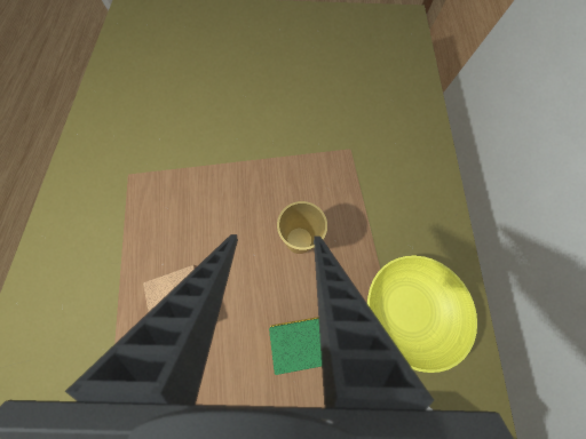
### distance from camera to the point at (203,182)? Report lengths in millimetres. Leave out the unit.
423

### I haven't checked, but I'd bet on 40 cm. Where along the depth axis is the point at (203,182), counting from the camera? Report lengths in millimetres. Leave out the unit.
423

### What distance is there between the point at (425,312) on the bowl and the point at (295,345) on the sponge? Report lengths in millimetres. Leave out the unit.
204

